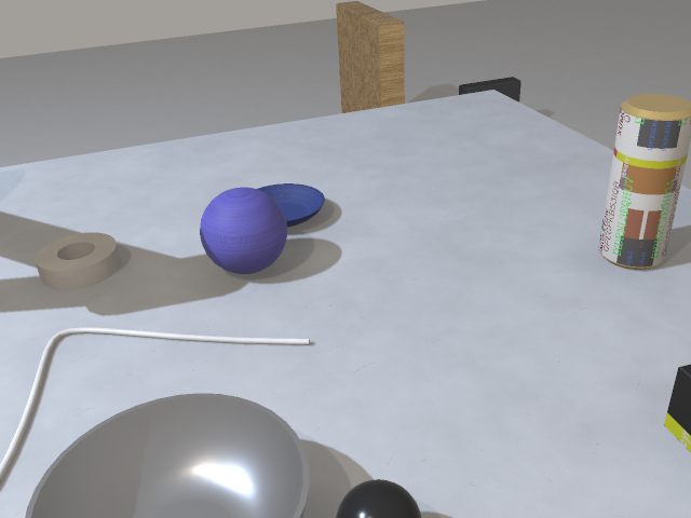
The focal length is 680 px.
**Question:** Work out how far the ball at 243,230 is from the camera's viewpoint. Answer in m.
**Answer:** 0.545 m

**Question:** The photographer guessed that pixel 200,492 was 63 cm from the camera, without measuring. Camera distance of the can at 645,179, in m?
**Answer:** 0.523 m

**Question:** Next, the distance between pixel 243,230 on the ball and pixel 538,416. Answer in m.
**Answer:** 0.263 m

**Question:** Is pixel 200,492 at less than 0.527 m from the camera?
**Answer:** yes

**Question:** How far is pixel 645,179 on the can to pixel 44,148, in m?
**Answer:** 2.815 m

